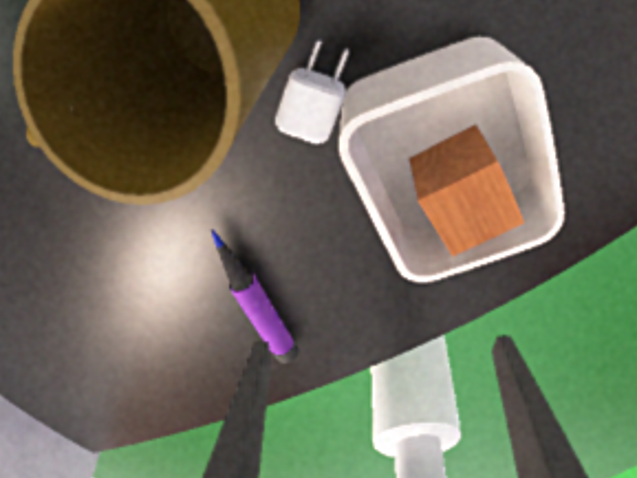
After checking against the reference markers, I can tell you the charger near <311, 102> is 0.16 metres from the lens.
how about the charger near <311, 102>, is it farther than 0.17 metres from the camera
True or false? False.
